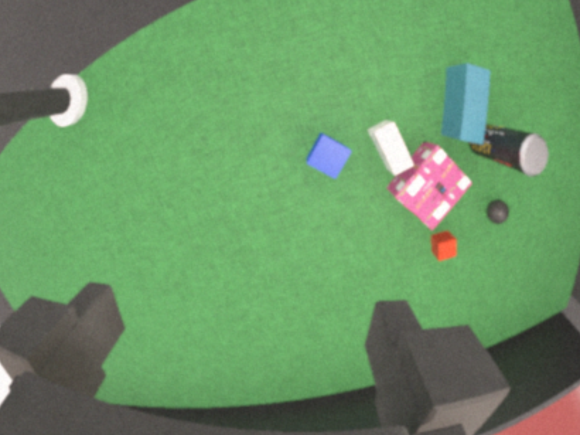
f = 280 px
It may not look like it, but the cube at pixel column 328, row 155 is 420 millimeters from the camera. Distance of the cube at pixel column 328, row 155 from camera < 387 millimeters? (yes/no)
No
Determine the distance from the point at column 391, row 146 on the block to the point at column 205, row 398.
885 millimeters
